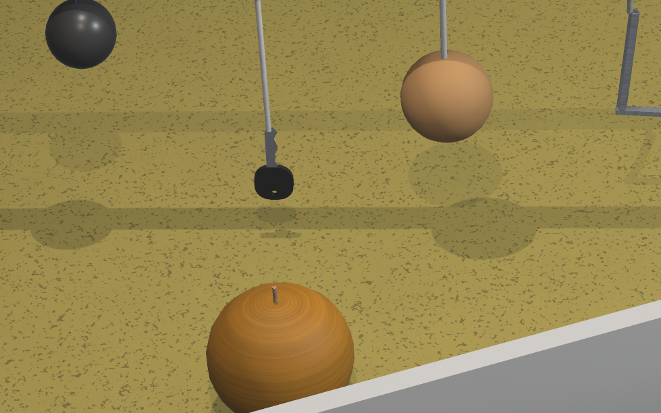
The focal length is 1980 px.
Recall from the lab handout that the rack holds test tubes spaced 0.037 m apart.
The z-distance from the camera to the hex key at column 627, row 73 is 1.189 m.
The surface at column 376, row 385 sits 1.049 m from the camera.
